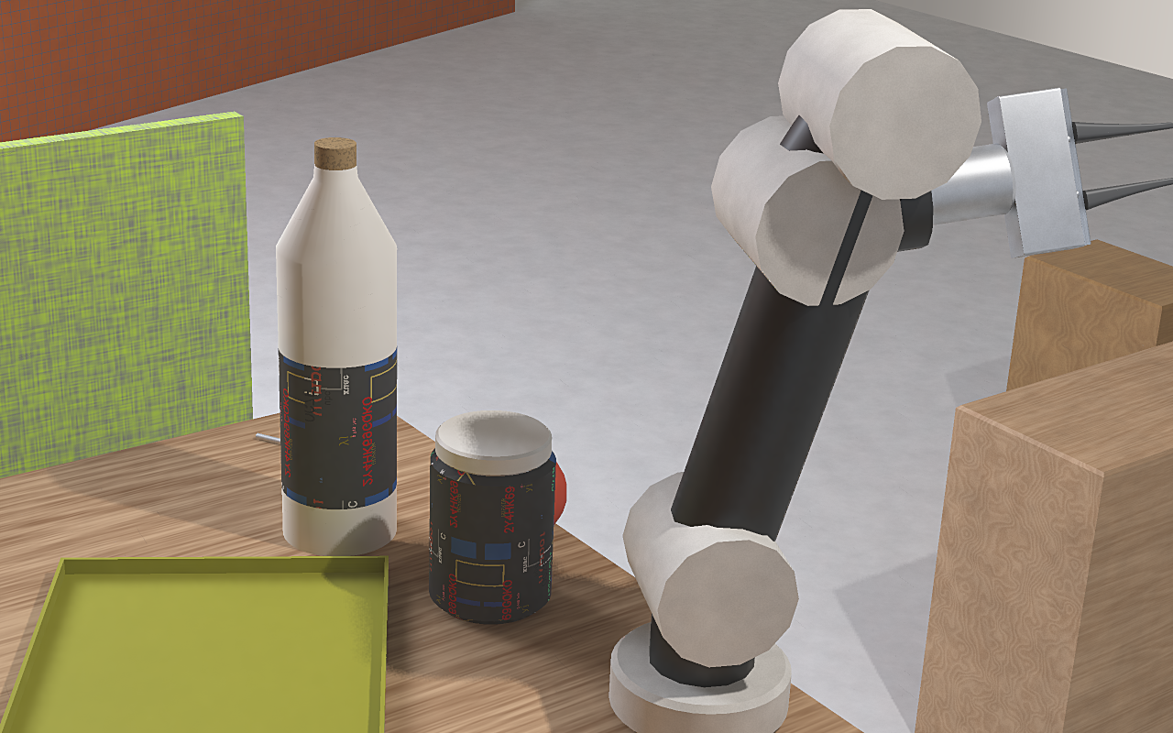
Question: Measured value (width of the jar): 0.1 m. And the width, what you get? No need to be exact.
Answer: 0.1 m

